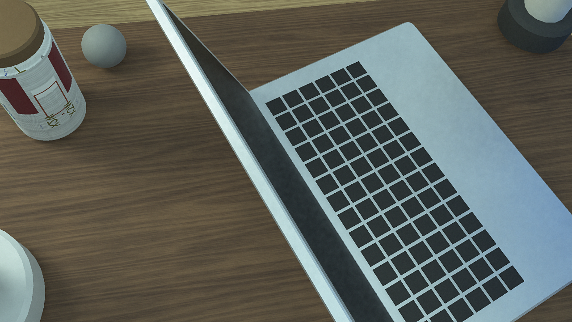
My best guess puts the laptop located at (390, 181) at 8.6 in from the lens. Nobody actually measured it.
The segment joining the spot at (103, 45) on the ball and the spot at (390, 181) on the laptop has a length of 11.9 in.
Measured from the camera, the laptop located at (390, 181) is 19.4 in away.
